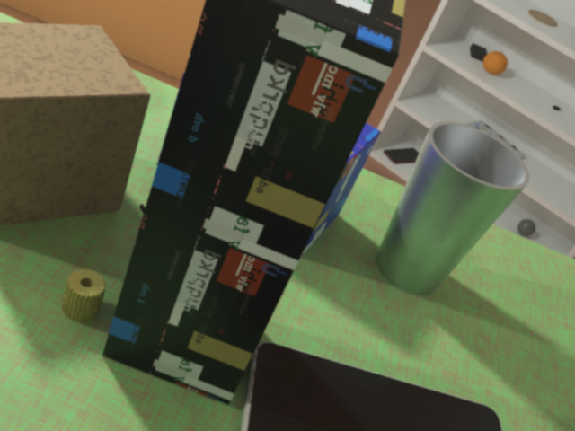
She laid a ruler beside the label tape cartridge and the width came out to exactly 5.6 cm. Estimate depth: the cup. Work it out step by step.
Real size ≈ 6.0 cm
Opposite edges: (408, 179), (478, 240)
Size in the image = √((478 − 408)² + (240 − 179)²) = 93 px
Focal length ≈ 730 px
Distance from the camera = focal length × real size ÷ size in the image = 730 × 6.0 ÷ 93 = 47.1 cm
